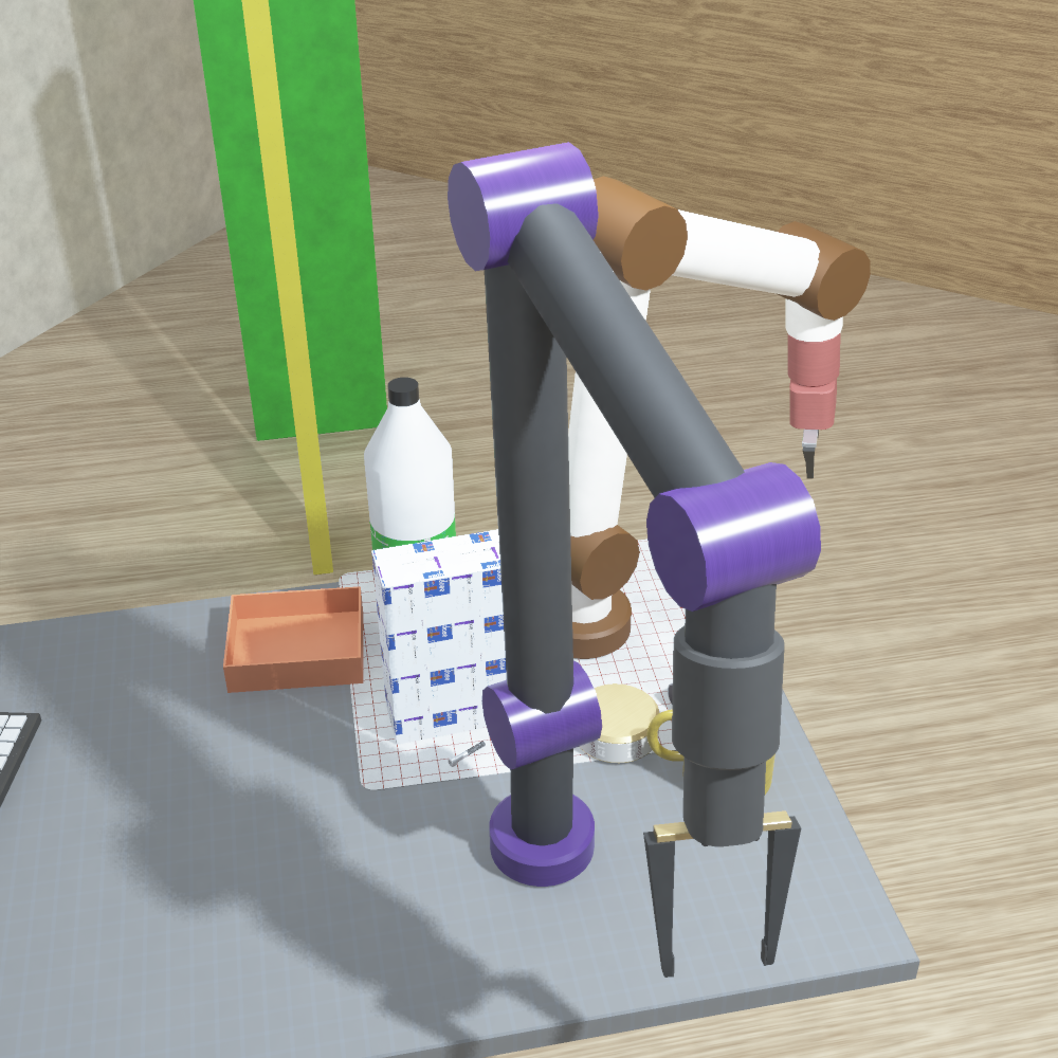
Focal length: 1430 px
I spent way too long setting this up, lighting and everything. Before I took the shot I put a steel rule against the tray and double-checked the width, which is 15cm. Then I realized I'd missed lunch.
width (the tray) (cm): 15
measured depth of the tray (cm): 160
